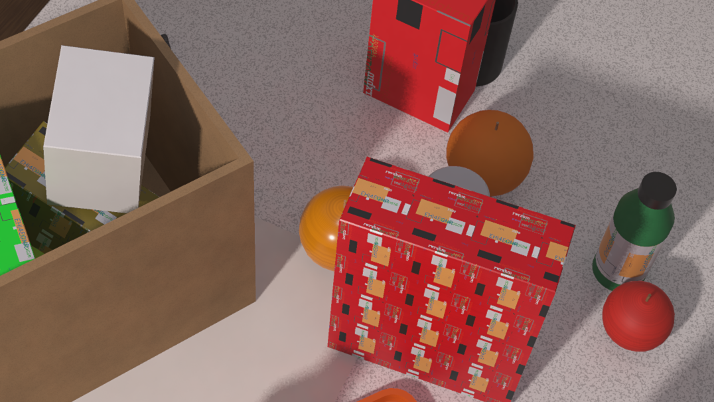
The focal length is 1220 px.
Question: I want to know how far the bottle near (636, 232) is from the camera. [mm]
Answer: The camera sees the bottle near (636, 232) at a depth of 1040 mm.

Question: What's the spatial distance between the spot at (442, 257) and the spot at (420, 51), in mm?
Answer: A string stretched from the spot at (442, 257) to the spot at (420, 51) would measure 306 mm.

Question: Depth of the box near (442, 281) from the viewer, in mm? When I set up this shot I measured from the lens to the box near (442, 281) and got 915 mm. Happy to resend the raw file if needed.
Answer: The z-distance from the camera to the box near (442, 281) is 915 mm.

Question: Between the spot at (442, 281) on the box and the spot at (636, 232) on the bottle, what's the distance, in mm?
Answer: The distance from the spot at (442, 281) on the box to the spot at (636, 232) on the bottle is 217 mm.

